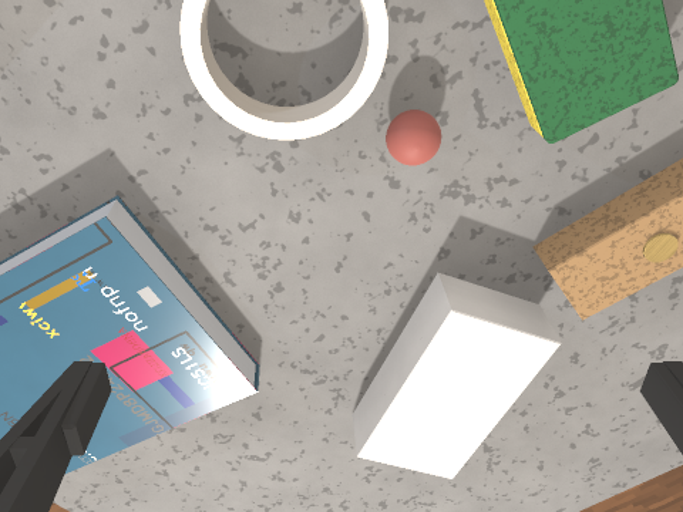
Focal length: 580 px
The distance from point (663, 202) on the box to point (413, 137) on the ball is 14.4 cm.
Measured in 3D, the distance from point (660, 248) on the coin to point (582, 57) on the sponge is 12.4 cm.
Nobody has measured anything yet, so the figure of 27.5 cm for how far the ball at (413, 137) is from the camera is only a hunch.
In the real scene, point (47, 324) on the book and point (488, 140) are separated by 27.5 cm, point to point.
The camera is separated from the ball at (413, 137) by 28.7 cm.
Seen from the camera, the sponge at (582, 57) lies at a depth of 27.2 cm.
